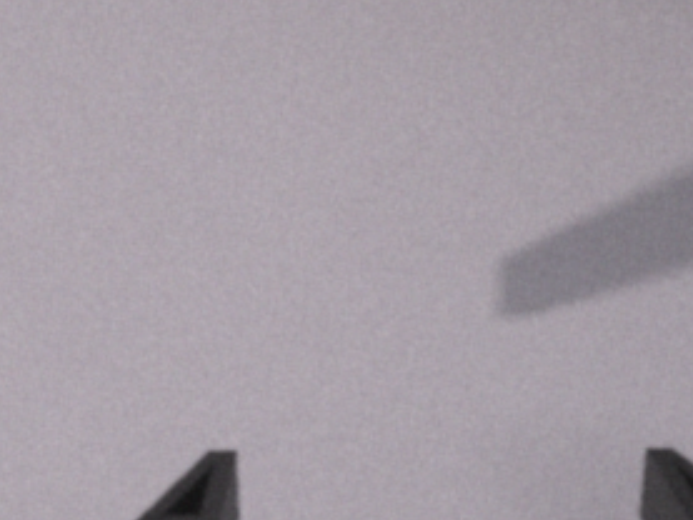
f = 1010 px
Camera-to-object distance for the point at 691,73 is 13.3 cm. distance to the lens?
13.3 cm
